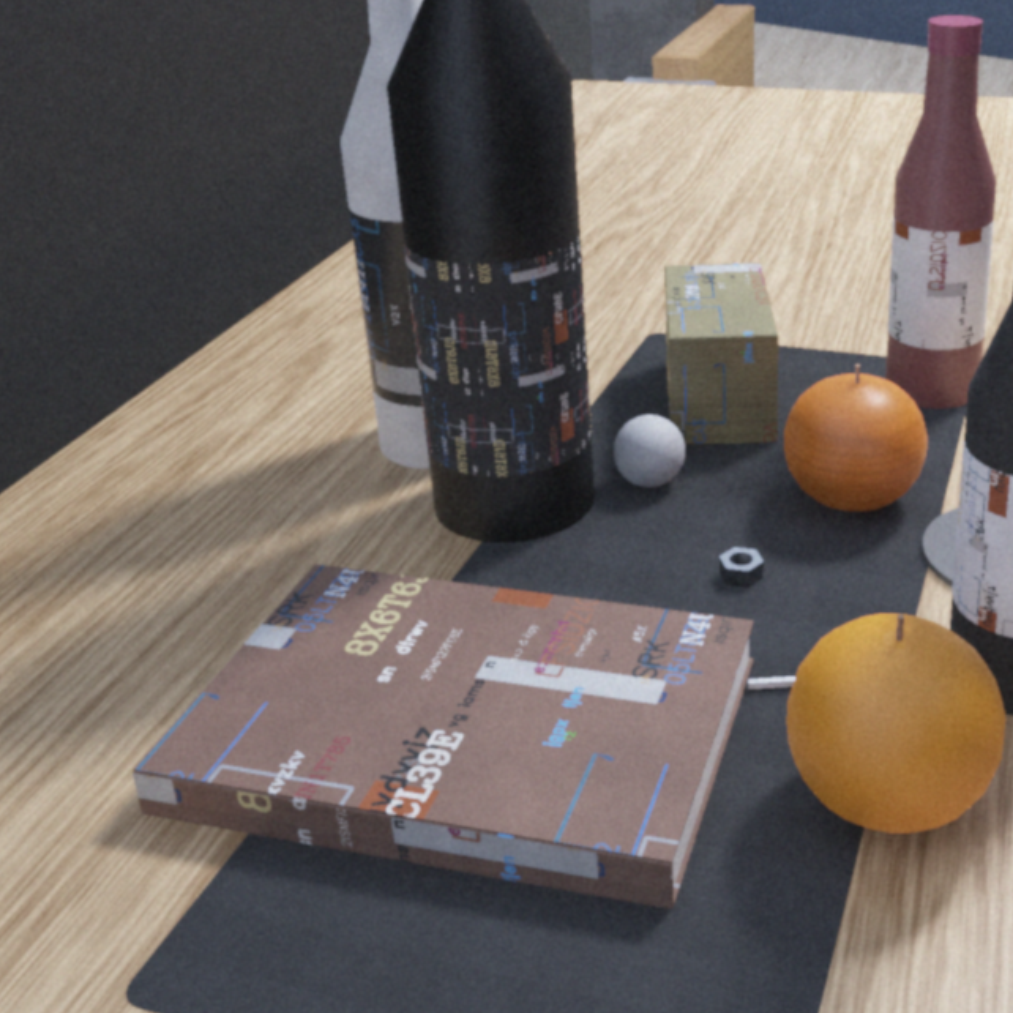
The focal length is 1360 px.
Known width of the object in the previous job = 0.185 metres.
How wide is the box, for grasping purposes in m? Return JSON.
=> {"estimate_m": 0.063}
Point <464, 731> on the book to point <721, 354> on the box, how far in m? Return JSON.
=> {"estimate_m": 0.301}
